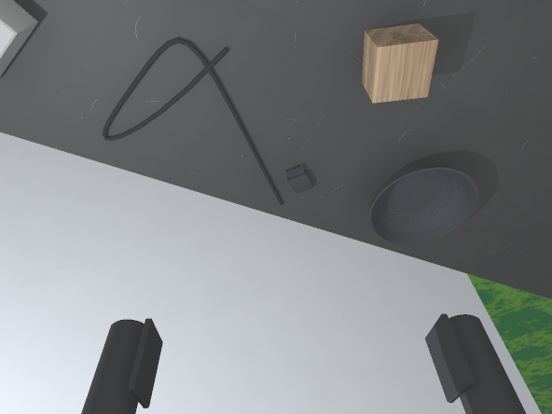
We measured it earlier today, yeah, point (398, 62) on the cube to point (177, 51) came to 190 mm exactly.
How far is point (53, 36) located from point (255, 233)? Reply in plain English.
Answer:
It comes to 466 mm.
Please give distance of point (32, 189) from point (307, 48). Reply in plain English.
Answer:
Straight line: 499 mm.
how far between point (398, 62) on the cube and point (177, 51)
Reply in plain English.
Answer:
The answer is 190 mm.
